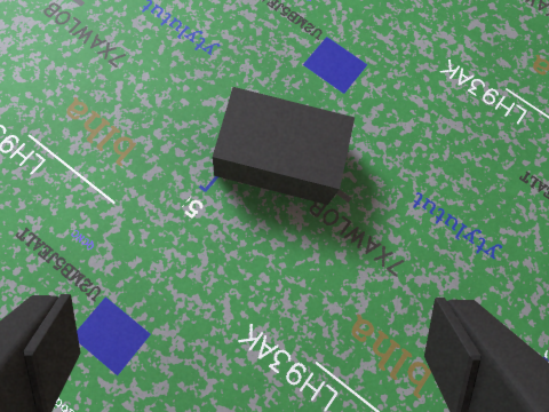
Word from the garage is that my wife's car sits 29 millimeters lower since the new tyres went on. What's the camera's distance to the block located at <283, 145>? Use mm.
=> 257
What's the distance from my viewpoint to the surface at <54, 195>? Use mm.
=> 270
